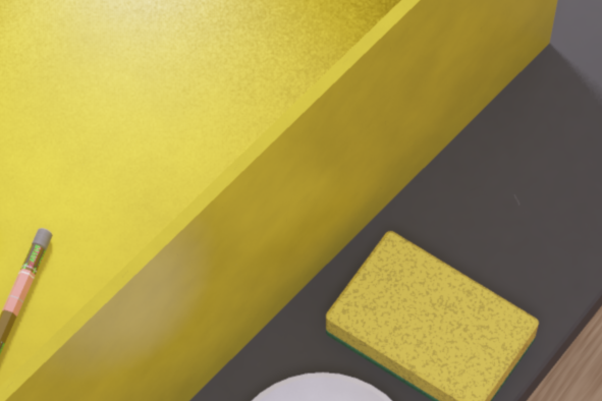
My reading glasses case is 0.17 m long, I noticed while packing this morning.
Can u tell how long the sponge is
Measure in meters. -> It's about 0.1 m long.
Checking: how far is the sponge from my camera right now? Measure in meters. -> About 1.4 m.
